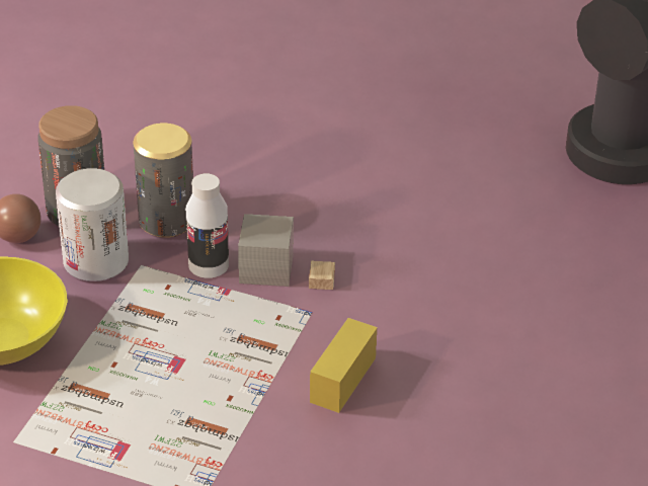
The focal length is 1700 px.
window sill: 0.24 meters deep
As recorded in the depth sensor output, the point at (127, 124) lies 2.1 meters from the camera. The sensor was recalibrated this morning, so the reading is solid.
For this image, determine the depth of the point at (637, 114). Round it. 2 meters
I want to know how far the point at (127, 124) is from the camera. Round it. 2.1 meters
